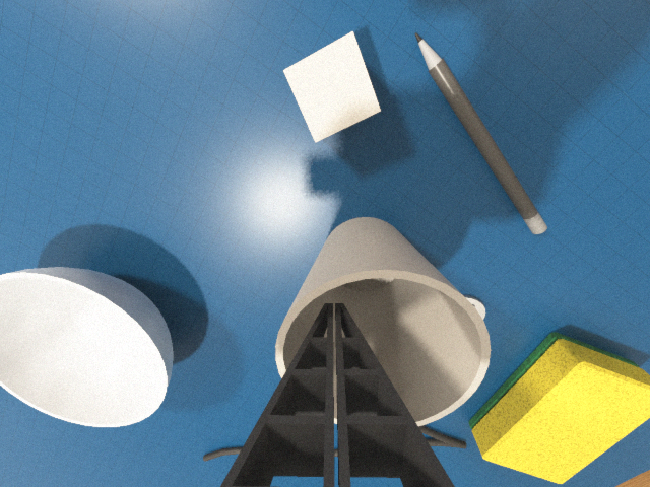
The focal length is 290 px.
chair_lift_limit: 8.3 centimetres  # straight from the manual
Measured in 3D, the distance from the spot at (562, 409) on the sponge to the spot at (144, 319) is 27.4 centimetres.
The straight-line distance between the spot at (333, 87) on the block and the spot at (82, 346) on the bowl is 26.4 centimetres.
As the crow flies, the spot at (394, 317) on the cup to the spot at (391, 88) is 12.5 centimetres.
